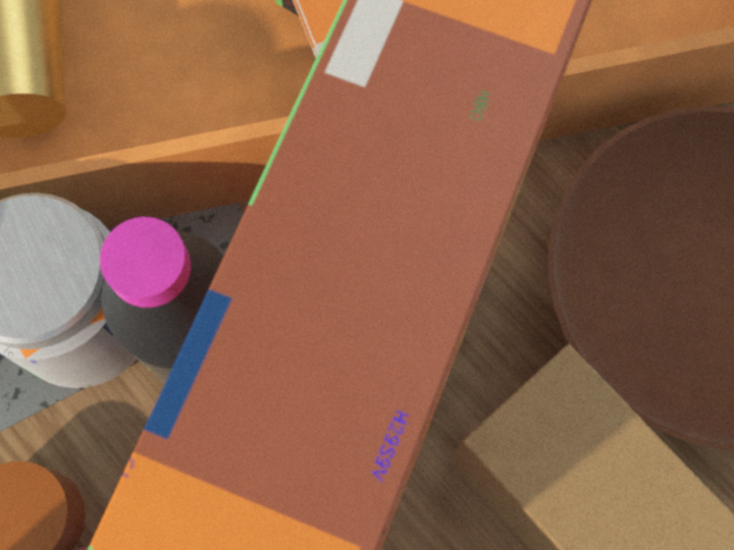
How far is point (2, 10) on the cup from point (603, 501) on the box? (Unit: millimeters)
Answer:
365 mm
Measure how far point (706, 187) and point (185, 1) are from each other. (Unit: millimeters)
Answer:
301 mm
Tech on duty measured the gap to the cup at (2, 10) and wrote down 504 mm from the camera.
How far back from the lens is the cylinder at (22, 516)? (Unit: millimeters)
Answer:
468 mm
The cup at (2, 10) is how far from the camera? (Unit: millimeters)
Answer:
504 mm
